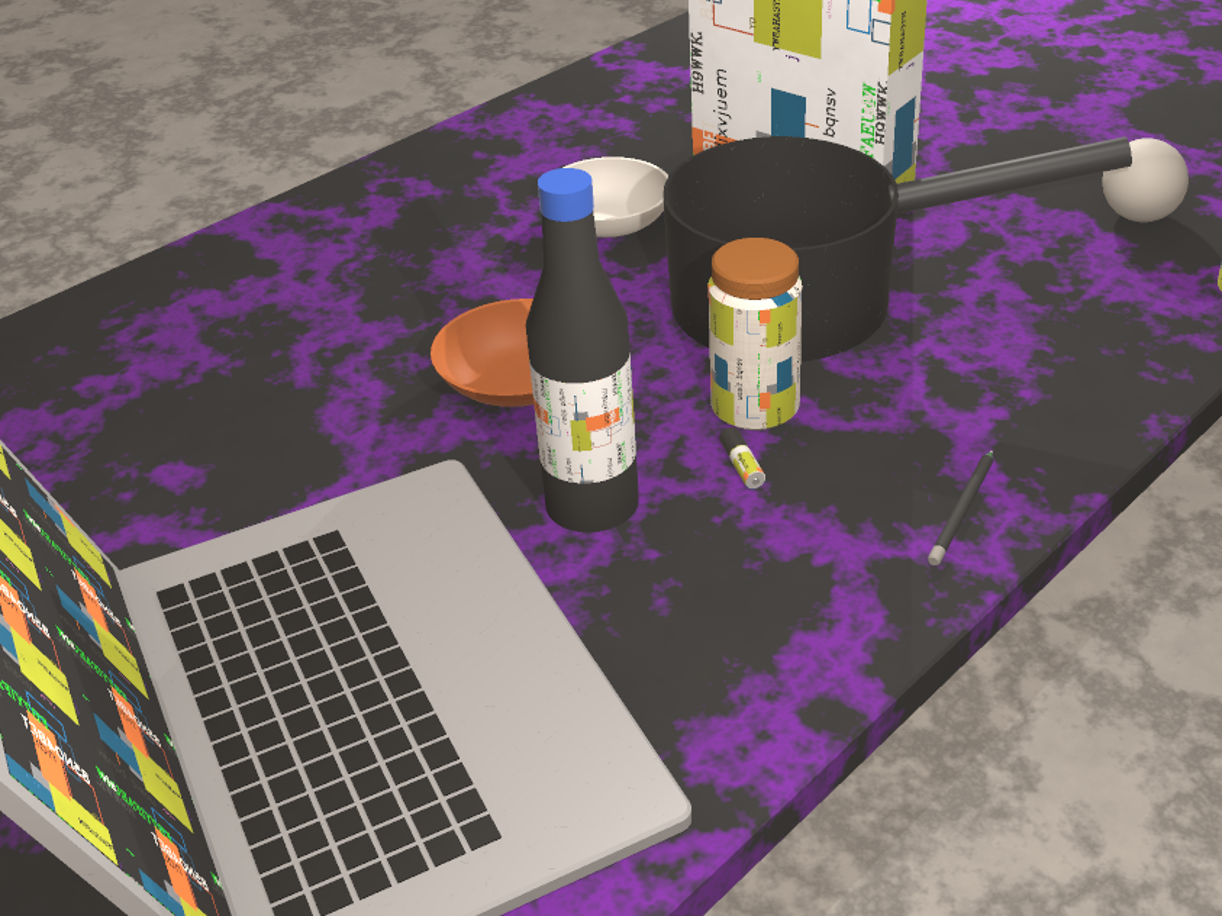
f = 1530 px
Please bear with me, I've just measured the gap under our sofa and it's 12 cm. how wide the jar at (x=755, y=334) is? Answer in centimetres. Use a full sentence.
The physical width of the jar at (x=755, y=334) comes out to 5.9 centimeters.
